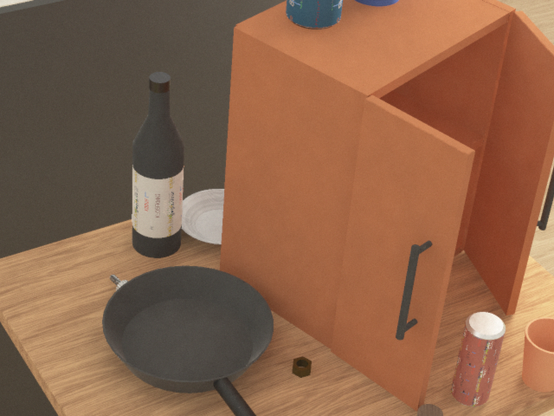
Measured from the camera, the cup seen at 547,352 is 1.7 meters away.
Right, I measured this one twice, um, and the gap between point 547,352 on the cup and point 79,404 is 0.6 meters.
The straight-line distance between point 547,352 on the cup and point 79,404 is 0.6 meters.
